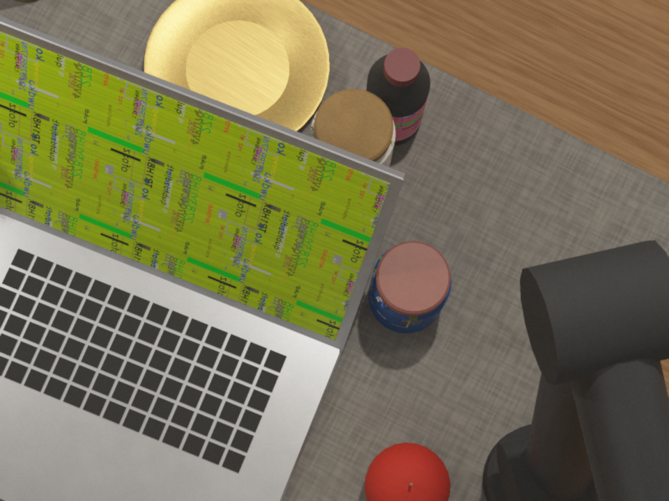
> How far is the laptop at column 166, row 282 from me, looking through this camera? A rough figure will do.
about 44 inches
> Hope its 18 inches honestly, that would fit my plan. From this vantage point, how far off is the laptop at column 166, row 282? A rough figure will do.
about 44 inches
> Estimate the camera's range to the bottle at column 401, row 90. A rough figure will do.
about 41 inches
